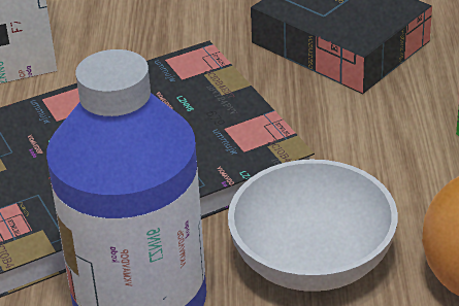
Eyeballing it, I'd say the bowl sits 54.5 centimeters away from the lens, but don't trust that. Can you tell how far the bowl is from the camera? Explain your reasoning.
True span ~ 8.1 cm
Endpoints: (229, 225), (396, 225)
Span in pixels = 396 - 229 = 167 px
Focal length ~ 1180 px
Depth = focal length * true span / span in pixels = 1180 * 8.1 / 167 = 57.2 cm
